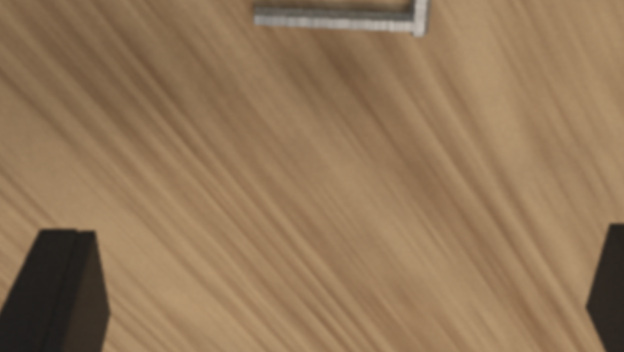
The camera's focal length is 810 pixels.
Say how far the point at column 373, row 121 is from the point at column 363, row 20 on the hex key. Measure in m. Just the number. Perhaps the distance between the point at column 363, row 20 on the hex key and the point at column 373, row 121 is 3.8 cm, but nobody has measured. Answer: 0.027
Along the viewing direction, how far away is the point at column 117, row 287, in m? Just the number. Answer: 0.232
